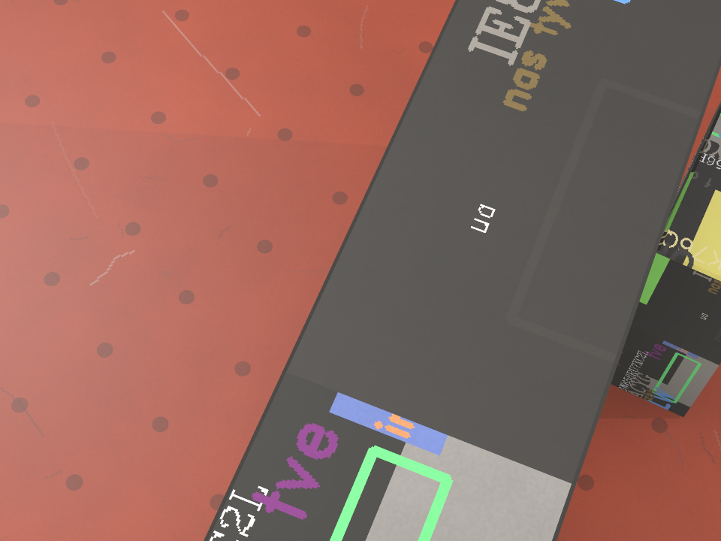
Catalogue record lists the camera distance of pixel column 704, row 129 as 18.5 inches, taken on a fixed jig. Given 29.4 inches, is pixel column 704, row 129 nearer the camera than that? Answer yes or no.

yes

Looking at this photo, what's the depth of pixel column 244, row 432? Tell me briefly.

16.3 inches.

